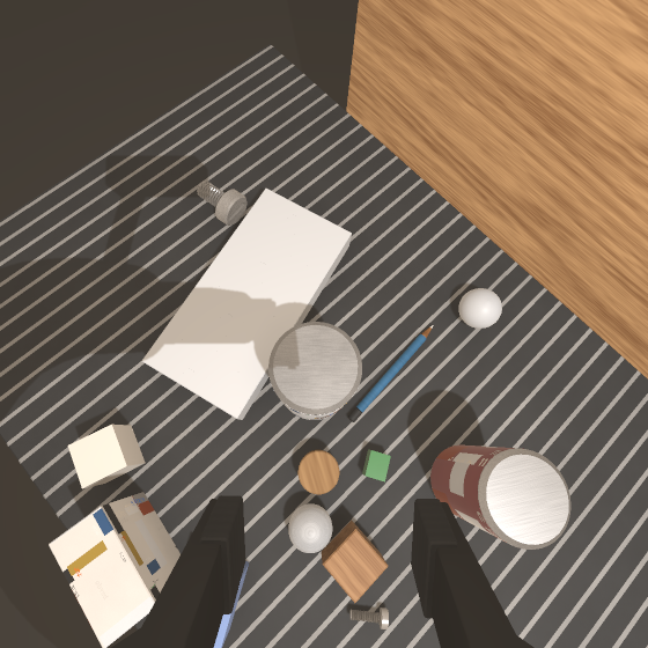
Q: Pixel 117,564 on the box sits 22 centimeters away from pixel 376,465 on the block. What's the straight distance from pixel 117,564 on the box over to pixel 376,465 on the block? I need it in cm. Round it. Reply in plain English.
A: Between pixel 117,564 on the box and pixel 376,465 on the block, the distance is 22 centimeters.
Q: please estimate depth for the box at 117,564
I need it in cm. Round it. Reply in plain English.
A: Seen from the camera, the box at 117,564 lies at a depth of 29 centimeters.
